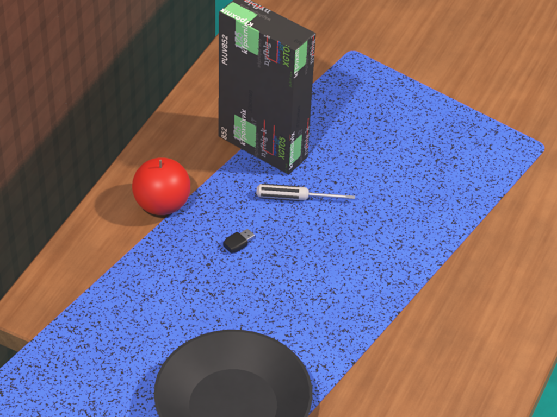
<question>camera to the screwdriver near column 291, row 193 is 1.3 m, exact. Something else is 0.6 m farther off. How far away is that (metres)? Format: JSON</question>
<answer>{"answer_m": 1.9}</answer>
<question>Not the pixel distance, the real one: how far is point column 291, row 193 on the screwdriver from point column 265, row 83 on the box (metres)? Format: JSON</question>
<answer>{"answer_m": 0.1}</answer>
